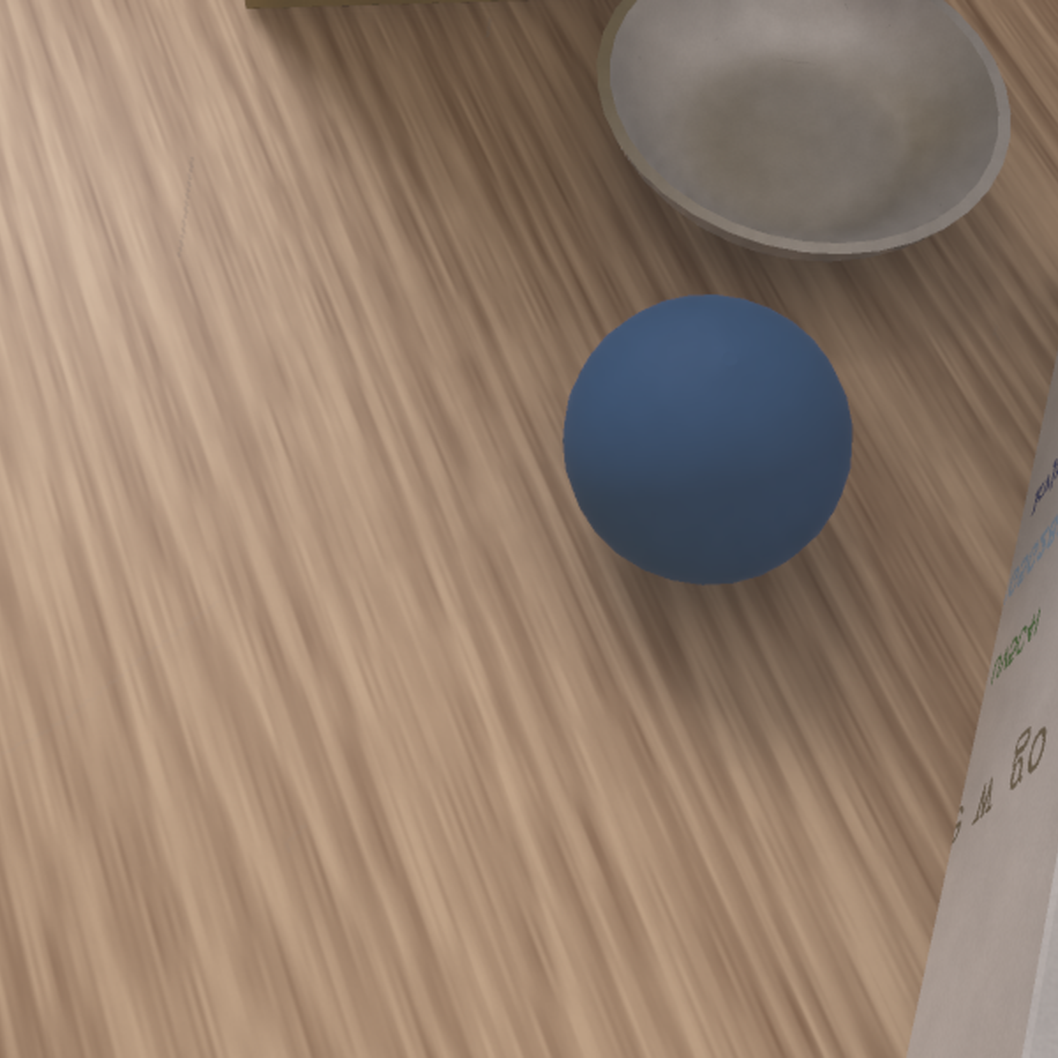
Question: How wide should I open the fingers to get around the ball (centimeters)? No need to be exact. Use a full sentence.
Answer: The physical width of the ball comes out to 5 centimeters.

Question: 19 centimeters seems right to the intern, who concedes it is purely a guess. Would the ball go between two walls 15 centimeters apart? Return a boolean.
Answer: True

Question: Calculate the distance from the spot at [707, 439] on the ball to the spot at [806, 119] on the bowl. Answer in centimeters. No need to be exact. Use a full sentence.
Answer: In the real scene, the spot at [707, 439] on the ball and the spot at [806, 119] on the bowl are separated by 14 centimeters, point to point.

